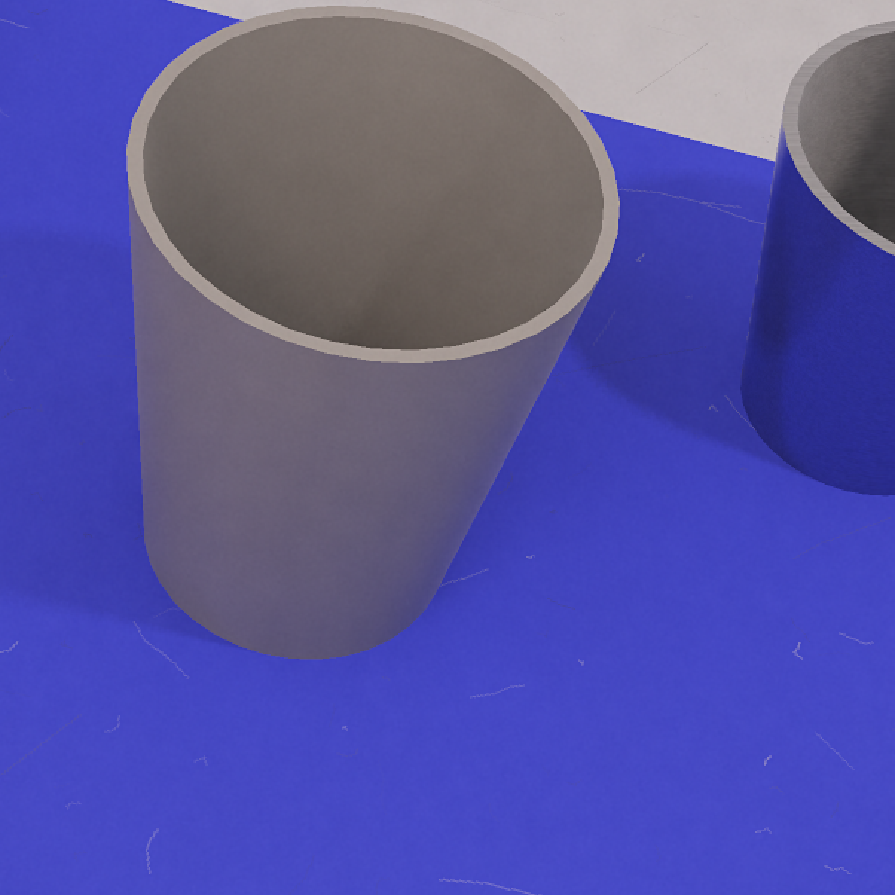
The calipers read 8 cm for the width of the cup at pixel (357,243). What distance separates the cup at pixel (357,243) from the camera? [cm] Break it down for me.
True size ≈ 8.0 cm (your figure)
Opposite edges: (130, 221), (523, 426)
Size in pixels = √((523 − 130)² + (426 − 221)²) = 443 px
Focal length ≈ 3120 px
Distance from the camera = focal length × true size ÷ size in pixels = 3120 × 8.0 ÷ 443 = 56.3 cm
